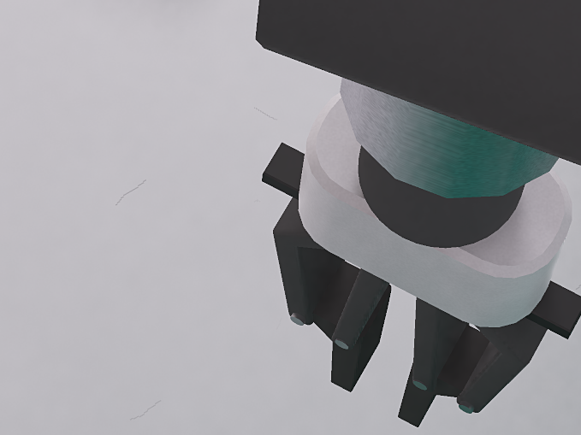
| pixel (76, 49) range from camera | 1.228 metres. |
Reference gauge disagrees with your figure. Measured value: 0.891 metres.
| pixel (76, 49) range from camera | 0.891 metres. |
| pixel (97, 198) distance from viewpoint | 0.879 metres. |
